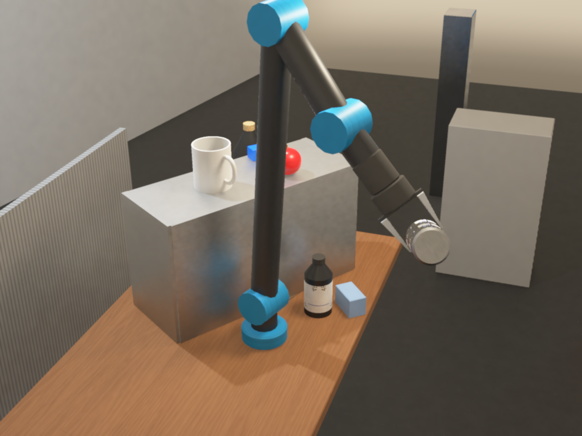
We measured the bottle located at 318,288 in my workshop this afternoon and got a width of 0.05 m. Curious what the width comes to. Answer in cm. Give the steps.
Actual size = 5.0 cm (given)
Answer: 5.0 cm
